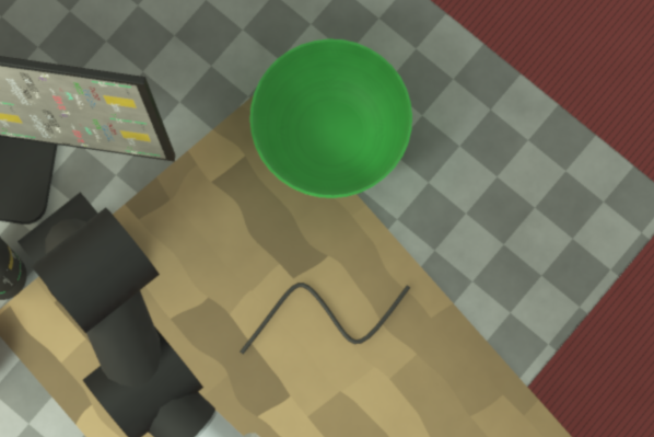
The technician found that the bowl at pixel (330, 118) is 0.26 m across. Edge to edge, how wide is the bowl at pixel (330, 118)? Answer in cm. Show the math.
Actual span = 26.0 cm (from the question)
There's nothing to calculate: the width is 26.0 cm.
